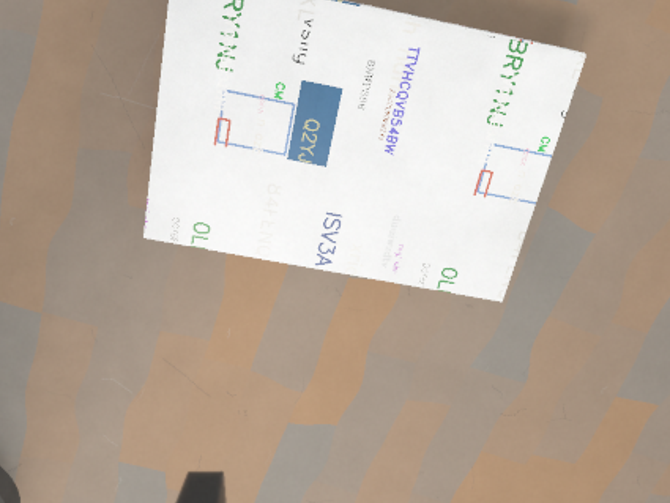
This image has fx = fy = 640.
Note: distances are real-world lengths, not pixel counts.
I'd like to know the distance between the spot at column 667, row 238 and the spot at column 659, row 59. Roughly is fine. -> Roughly 0.11 meters.
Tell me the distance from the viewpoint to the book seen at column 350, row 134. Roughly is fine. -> Around 0.33 meters.
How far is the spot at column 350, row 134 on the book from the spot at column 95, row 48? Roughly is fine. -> 0.14 meters
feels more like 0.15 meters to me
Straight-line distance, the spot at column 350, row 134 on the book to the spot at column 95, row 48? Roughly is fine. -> That's roughly 0.14 meters.
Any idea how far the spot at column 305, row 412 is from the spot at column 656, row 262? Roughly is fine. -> They're about 0.24 meters apart.
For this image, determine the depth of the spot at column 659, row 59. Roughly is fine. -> Somewhere near 0.35 meters.
